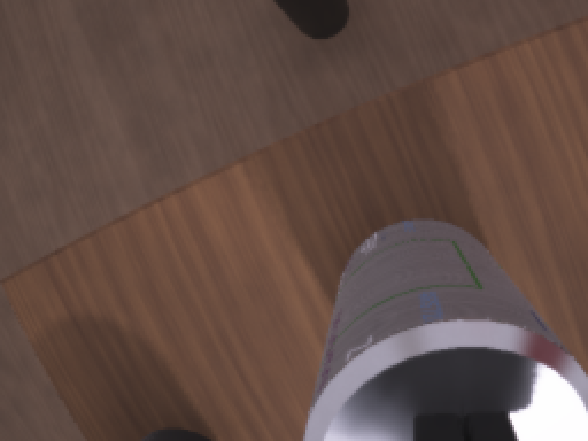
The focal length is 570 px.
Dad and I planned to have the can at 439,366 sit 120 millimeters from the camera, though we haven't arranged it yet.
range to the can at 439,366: 102 millimeters
